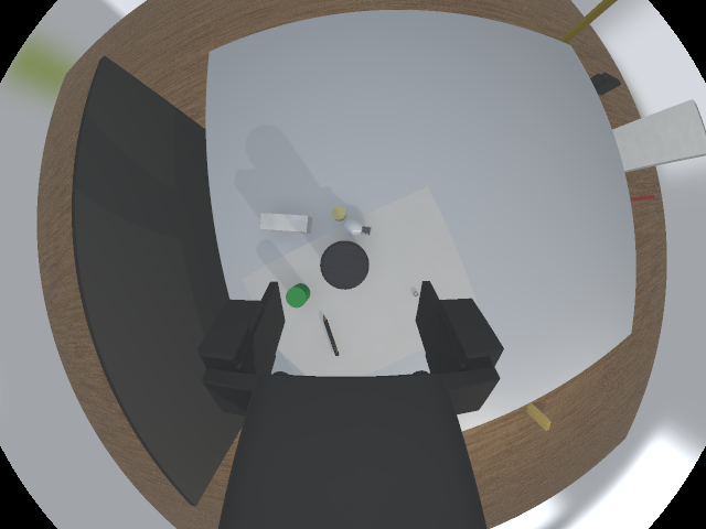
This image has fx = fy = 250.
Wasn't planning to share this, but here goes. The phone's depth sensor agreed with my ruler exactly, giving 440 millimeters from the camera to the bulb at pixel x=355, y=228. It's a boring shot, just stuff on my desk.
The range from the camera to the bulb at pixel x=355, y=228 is 440 millimeters.
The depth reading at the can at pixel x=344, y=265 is 363 millimeters.
